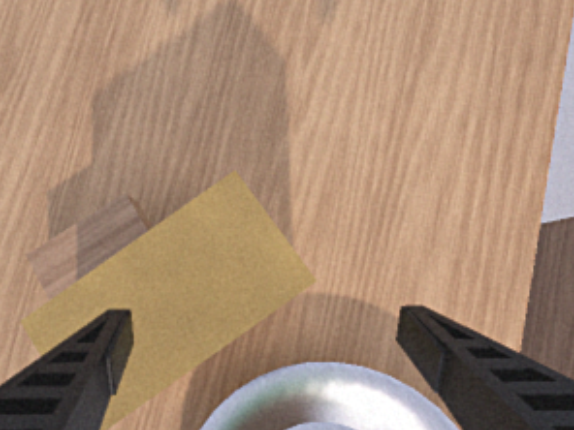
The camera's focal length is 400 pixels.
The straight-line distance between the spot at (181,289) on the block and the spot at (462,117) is 7.2 inches.
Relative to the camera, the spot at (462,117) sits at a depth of 9.4 inches.
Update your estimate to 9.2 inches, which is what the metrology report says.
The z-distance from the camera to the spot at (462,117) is 9.2 inches.
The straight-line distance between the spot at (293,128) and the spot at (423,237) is 3.5 inches.
